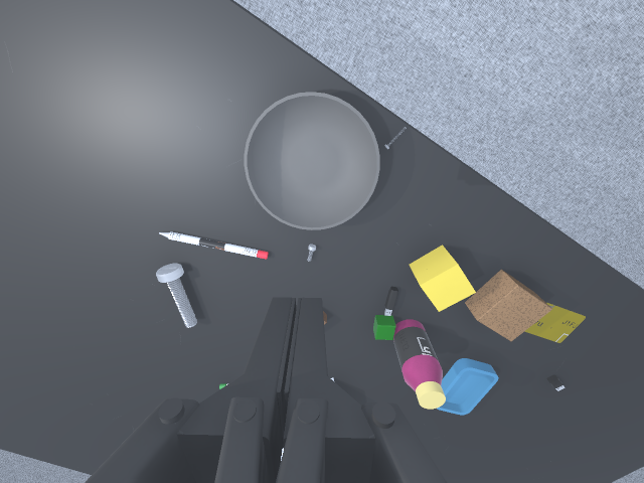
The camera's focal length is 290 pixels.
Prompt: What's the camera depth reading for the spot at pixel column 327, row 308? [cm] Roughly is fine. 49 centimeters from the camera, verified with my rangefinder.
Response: That's given as 49 centimeters.

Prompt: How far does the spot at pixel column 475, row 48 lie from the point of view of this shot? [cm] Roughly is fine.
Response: The camera is 111 centimeters from the spot at pixel column 475, row 48.

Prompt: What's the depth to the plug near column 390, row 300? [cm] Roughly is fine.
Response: 46 centimeters.

